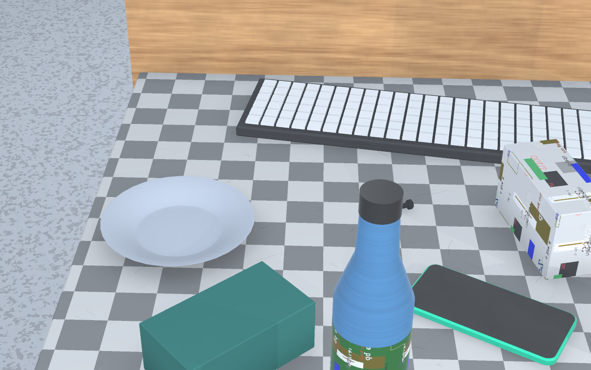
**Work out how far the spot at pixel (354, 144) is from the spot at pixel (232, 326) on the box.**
~15.4 in

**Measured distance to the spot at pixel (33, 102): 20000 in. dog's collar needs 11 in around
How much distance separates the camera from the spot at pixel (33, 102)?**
It looks closer to 104.9 in, so I'd double-check that 20000 in.

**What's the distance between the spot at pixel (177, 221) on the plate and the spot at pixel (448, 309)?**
~11.9 in

